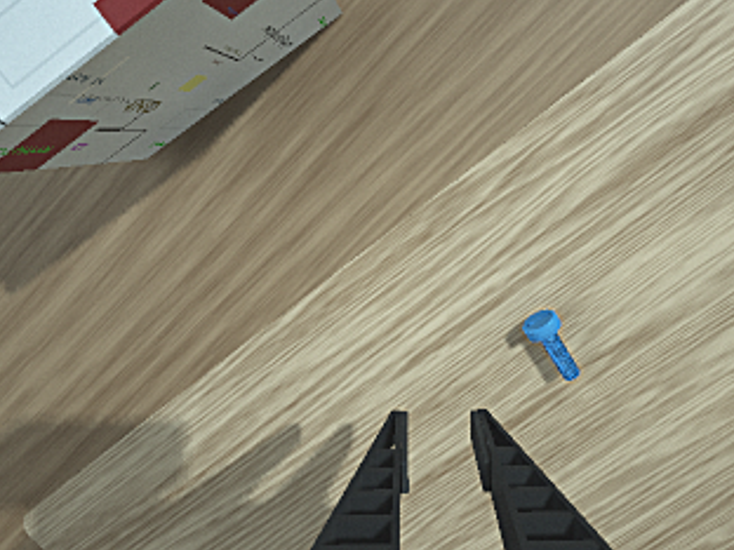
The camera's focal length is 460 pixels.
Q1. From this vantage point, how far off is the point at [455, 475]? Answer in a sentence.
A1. Relative to the camera, the point at [455, 475] sits at a depth of 22.5 centimetres.

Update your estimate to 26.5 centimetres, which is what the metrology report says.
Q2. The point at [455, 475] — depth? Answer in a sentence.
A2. The distance between the lens and the point at [455, 475] is 26.5 centimetres.

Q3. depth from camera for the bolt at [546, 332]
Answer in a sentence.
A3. The bolt at [546, 332] sits 21.5 centimetres from the camera.

